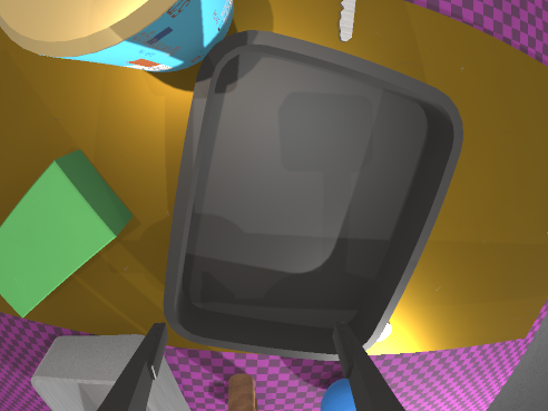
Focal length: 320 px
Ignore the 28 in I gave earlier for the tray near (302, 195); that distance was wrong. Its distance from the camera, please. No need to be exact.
approx. 8 in
